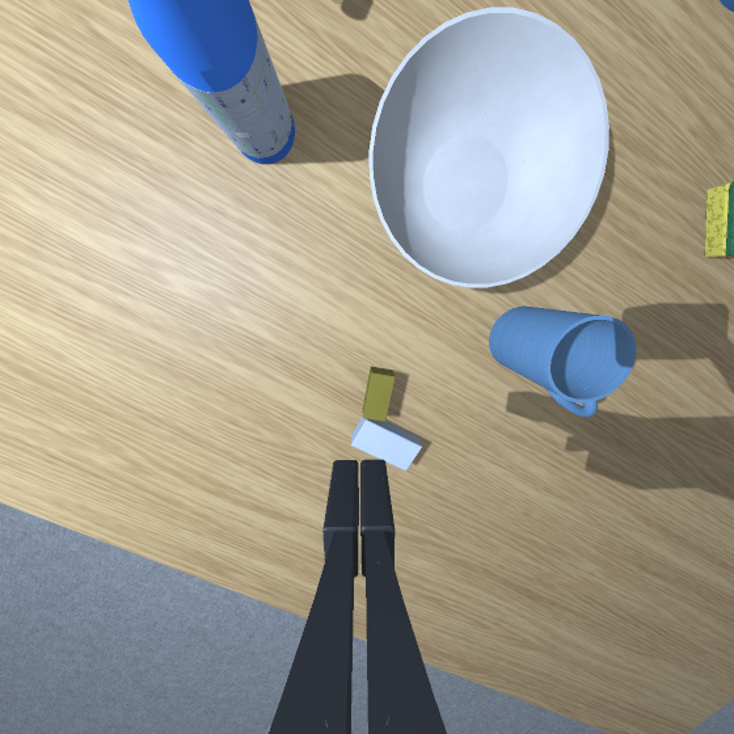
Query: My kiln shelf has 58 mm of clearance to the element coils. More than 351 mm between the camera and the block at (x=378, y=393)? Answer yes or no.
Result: no
